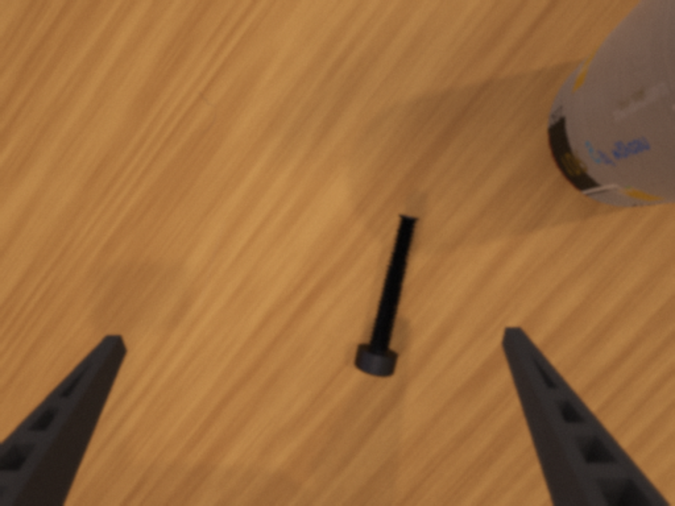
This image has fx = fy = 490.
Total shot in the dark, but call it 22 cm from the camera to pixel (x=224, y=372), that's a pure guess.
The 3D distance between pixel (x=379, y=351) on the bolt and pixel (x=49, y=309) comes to 14.2 cm.
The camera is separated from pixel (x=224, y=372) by 19.5 cm.
